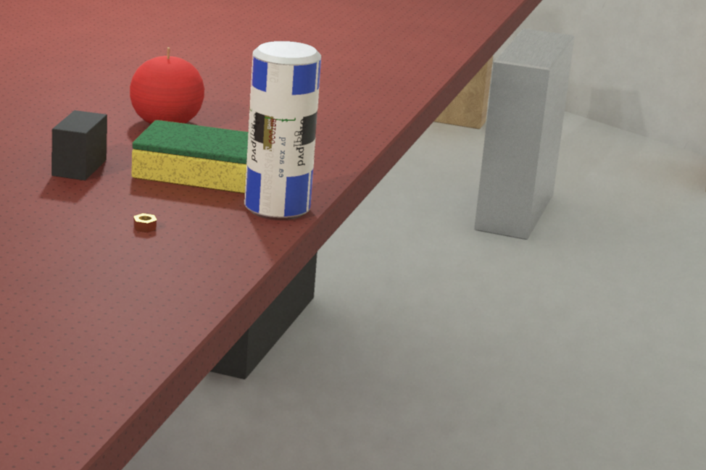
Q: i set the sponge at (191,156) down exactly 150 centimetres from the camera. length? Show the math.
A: Depth ≈ 150.0 cm (from the question)
Edge pixels: (133, 148), (246, 162)
Apparent size = sqrt((246 - 133)^2 + (162 - 148)^2) = 114 px
Focal length ≈ 1520 px
True size = depth * apparent size / focal length = 150.0 * 114 / 1520 = 11.2 cm
